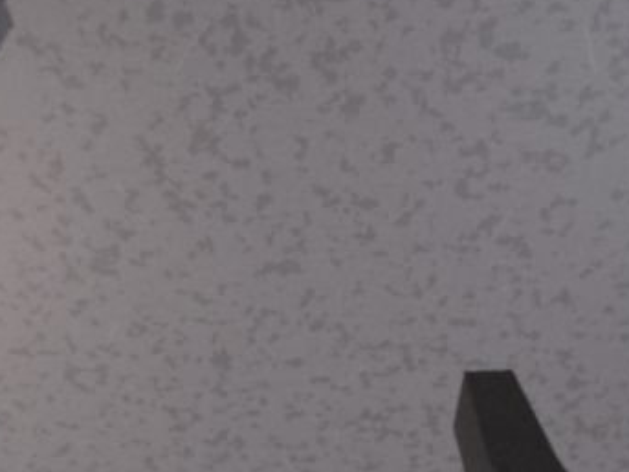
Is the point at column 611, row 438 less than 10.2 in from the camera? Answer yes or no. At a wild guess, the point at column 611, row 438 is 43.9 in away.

No

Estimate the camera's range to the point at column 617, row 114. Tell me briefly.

About 9.9 in from the camera.

